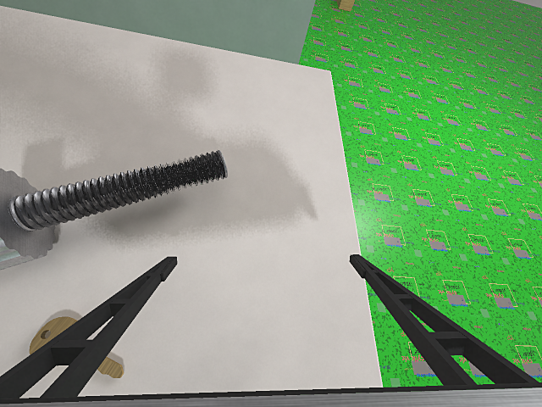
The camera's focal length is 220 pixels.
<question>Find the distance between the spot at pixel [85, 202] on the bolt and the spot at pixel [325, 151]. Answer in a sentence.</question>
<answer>In the real scene, the spot at pixel [85, 202] on the bolt and the spot at pixel [325, 151] are separated by 17.9 cm, point to point.</answer>
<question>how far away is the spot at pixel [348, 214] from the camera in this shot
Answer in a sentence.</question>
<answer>The camera is separated from the spot at pixel [348, 214] by 17.6 cm.</answer>
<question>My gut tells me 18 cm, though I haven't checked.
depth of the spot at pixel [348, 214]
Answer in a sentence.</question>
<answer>The camera is separated from the spot at pixel [348, 214] by 17.6 cm.</answer>
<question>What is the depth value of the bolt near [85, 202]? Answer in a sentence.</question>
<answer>The camera sees the bolt near [85, 202] at a depth of 11.6 cm.</answer>
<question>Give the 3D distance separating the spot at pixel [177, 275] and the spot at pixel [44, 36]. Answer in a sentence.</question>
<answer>The direct distance between the spot at pixel [177, 275] and the spot at pixel [44, 36] works out to 27.6 cm.</answer>
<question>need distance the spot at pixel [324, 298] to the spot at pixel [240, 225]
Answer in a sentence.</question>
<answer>A straight line from the spot at pixel [324, 298] to the spot at pixel [240, 225] would be 7.4 cm long.</answer>
